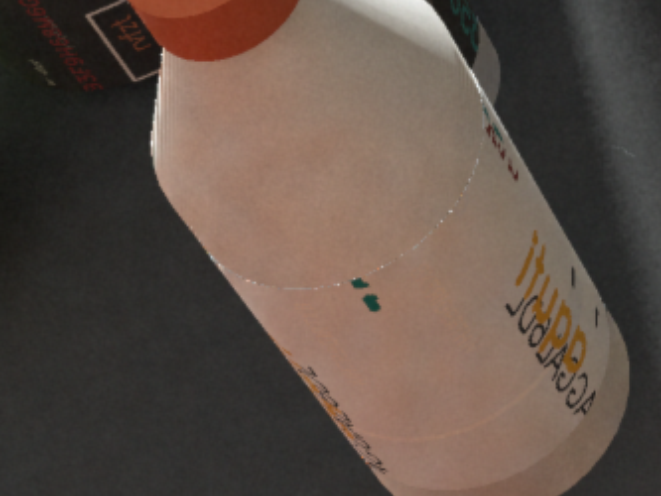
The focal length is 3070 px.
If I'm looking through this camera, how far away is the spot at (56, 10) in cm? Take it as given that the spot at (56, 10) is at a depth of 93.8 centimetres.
93.8 centimetres
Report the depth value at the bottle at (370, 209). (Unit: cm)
approx. 72.5 centimetres
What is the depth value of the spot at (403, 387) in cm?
approx. 78.4 centimetres
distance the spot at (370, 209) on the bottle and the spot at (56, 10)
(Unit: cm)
approx. 24 centimetres
